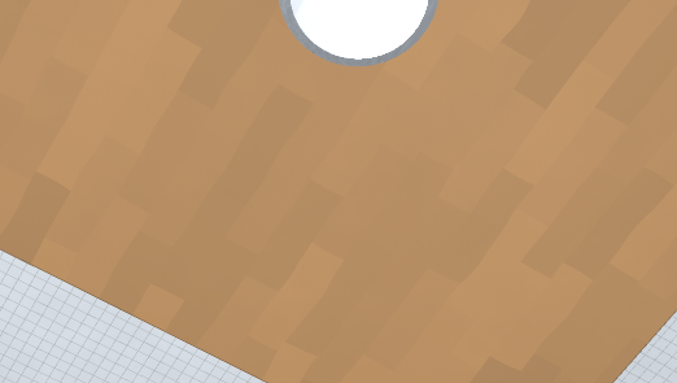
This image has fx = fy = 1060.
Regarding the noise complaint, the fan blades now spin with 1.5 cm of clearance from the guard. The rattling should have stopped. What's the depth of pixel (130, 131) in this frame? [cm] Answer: 50.5 cm
